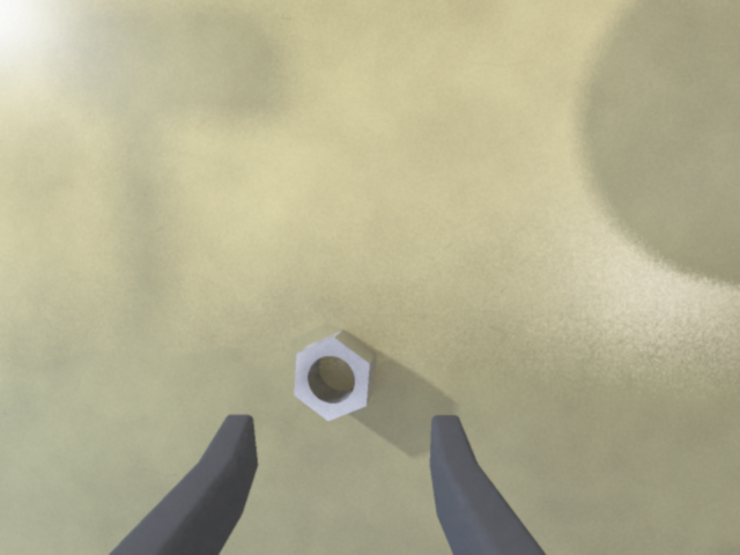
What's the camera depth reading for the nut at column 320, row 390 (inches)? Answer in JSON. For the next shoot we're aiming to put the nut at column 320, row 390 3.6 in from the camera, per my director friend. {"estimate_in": 7.2}
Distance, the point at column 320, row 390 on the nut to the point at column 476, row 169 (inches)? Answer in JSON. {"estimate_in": 3.7}
